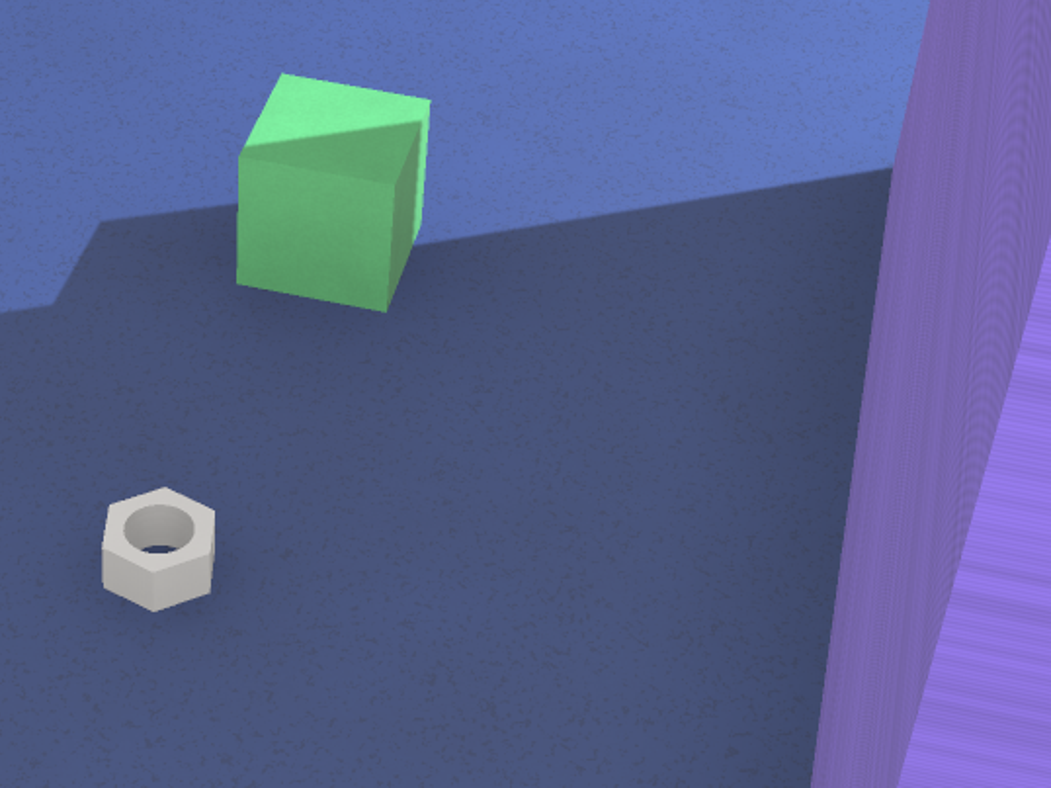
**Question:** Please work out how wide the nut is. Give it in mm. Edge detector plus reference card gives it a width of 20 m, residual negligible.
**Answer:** About 20 mm, going by the photo. Is 20 m a typo?

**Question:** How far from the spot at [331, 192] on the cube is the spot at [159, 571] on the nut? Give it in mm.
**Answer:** Looks like 98 mm.

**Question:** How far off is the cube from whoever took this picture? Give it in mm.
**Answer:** I'd say 487 mm.

